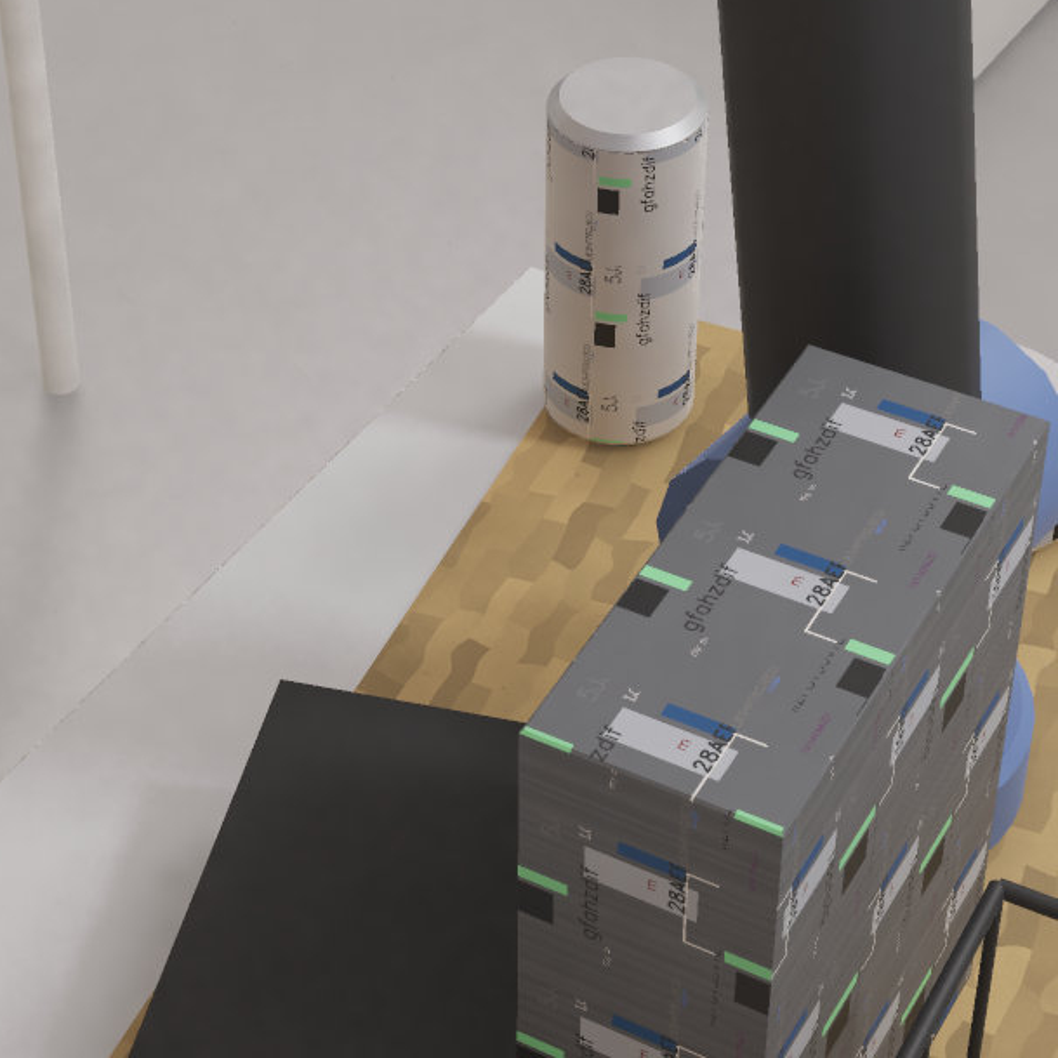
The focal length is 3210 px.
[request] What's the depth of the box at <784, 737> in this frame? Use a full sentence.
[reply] Seen from the camera, the box at <784, 737> lies at a depth of 72.5 centimetres.
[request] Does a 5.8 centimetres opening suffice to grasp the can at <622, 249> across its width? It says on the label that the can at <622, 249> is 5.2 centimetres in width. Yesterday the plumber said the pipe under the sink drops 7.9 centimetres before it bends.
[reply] Yep
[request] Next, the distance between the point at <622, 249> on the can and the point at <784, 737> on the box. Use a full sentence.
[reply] Between the point at <622, 249> on the can and the point at <784, 737> on the box, the distance is 36.7 centimetres.
